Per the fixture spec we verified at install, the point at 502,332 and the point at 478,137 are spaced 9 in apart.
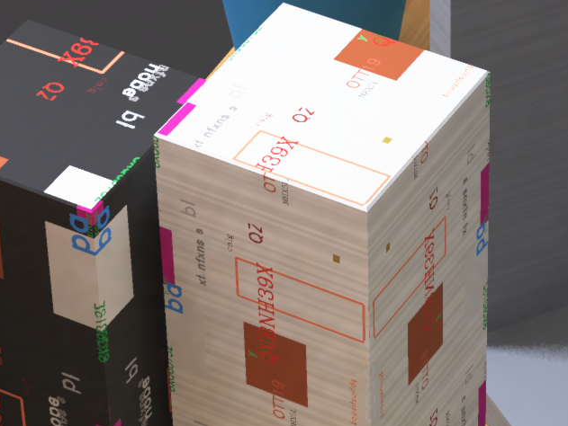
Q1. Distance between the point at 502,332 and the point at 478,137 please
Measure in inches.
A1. 9 in.

